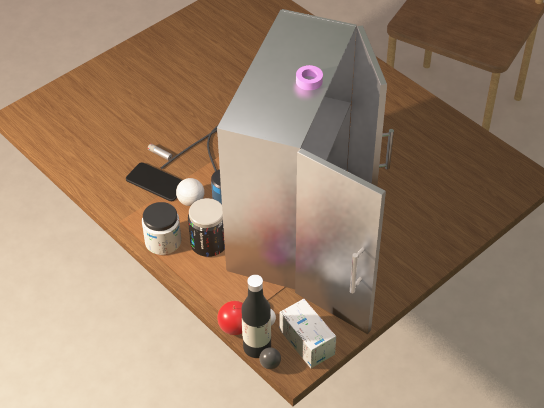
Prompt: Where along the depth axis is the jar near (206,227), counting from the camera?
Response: I'd estimate 2.39m.

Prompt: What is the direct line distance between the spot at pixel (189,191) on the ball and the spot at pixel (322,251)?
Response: Estimated: 0.44m.

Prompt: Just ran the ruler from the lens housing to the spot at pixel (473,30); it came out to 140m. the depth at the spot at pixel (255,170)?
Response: Maybe 2.16m.

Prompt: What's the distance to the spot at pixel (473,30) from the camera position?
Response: Roughly 3.68m. The 140m figure must have the wrong number or unit.

